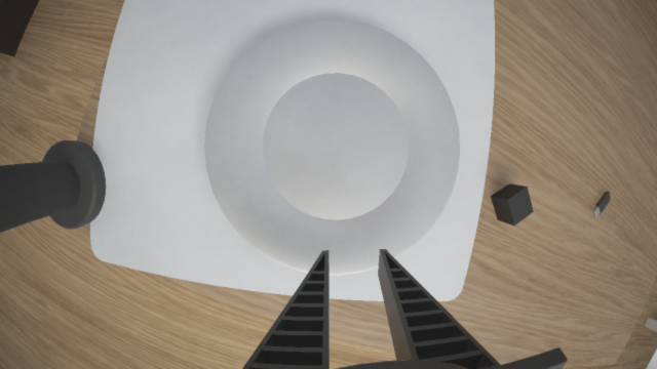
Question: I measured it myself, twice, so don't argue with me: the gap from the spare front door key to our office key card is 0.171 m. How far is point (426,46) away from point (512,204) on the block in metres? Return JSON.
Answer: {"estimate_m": 0.181}

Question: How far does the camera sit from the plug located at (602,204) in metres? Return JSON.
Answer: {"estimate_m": 0.316}

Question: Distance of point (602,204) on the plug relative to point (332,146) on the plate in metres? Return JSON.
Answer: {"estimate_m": 0.407}

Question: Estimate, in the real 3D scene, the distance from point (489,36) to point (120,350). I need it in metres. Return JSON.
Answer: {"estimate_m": 1.525}

